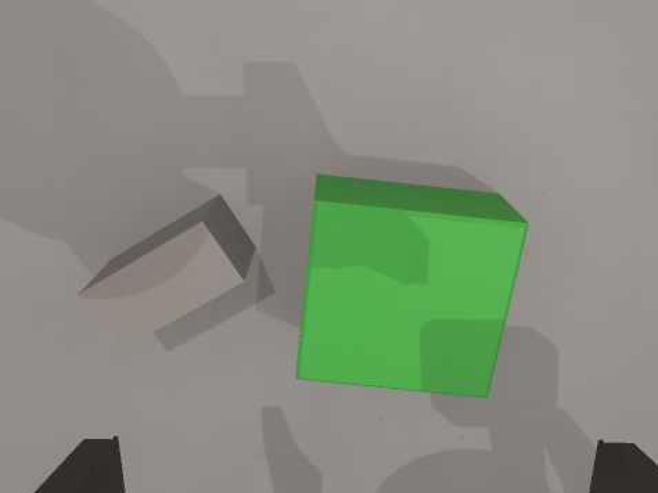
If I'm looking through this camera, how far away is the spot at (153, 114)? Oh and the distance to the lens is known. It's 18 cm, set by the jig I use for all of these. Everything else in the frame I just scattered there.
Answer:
18 cm
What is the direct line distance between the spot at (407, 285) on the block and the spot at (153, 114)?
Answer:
Approx. 9.1 cm
